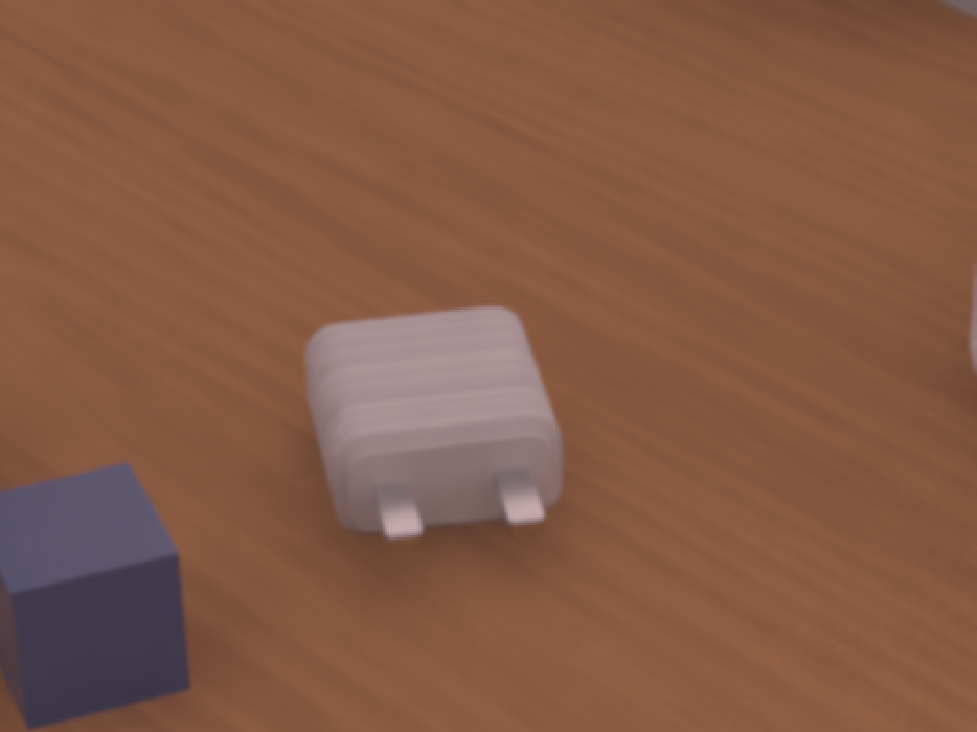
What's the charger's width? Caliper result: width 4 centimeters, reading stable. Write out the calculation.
Actual size = 4.0 cm (as stated)
Answer: 4.0 cm
